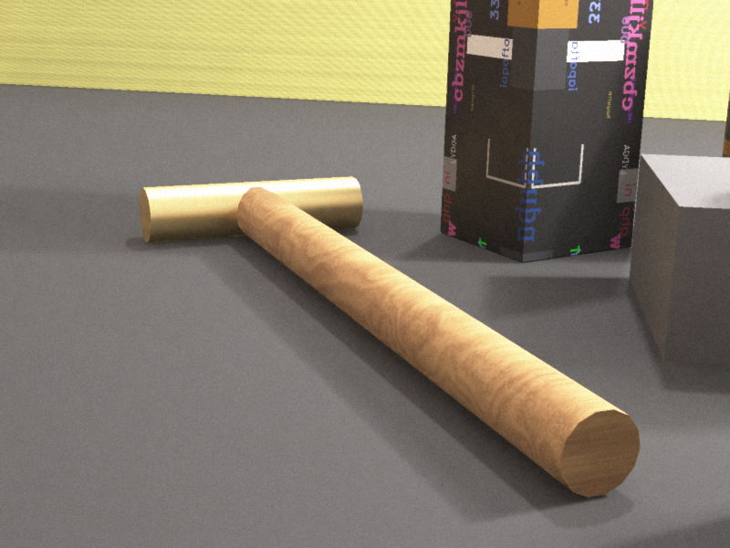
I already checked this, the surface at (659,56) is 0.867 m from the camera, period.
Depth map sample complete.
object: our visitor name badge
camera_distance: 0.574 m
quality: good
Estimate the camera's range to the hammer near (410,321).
~0.313 m
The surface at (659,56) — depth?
0.867 m
